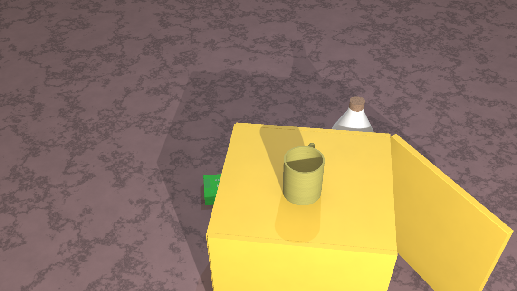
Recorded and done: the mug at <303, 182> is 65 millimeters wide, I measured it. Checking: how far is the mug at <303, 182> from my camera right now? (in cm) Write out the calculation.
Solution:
True size = 6.5 cm (your figure)
Opposite edges: (283, 173), (322, 174)
Apparent size = sqrt((322 - 283)**2 + (174 - 173)**2) = 39 px
Focal length ~ 530 px
Depth = focal length * true size / apparent size = 530 * 6.5 / 39 = 88.3 cm
